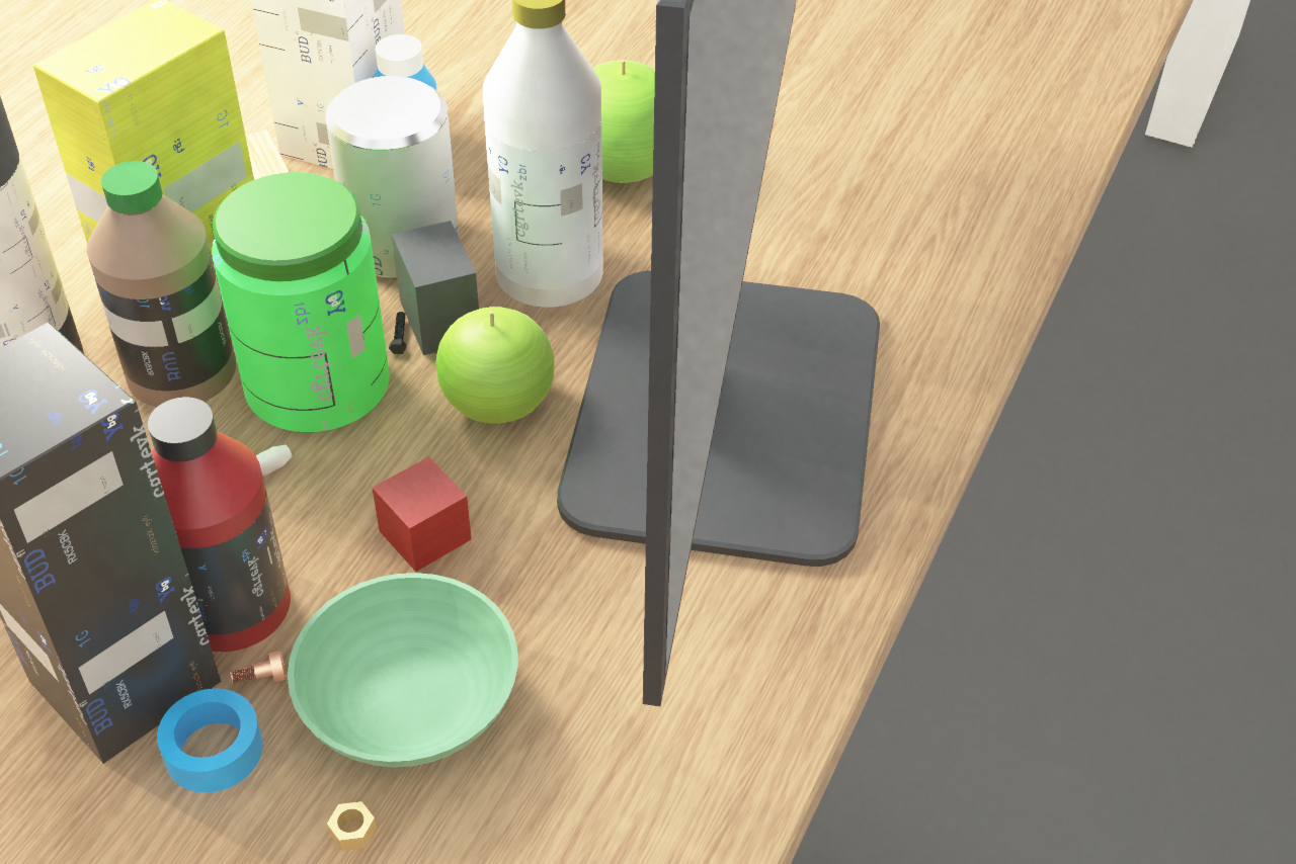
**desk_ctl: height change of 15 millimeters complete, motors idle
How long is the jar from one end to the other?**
149 millimeters

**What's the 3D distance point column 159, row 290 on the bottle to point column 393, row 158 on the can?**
164 millimeters

